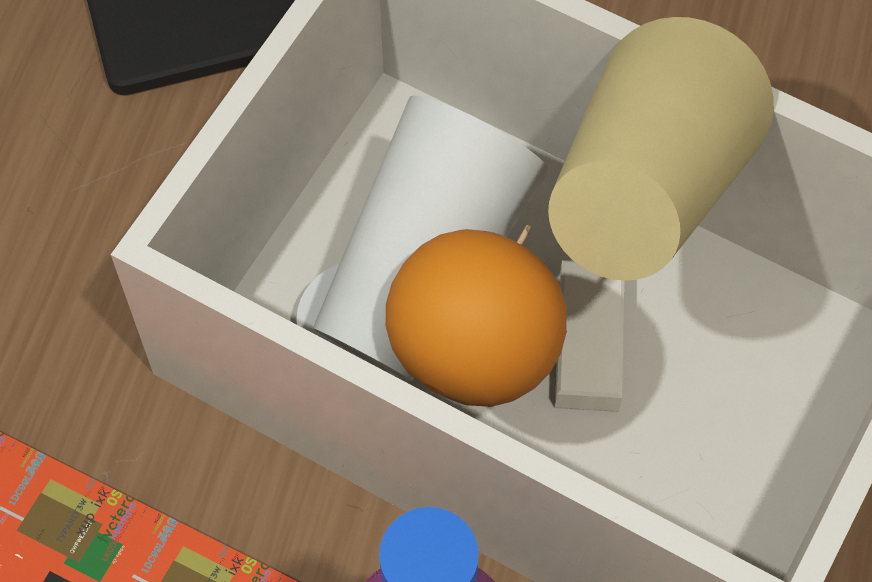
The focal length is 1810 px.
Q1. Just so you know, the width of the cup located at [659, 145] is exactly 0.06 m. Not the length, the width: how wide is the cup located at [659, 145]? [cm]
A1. 6 cm

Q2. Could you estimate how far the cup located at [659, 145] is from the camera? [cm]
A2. roughly 63.1 cm

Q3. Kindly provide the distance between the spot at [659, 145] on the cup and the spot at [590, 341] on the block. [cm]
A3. roughly 14.5 cm

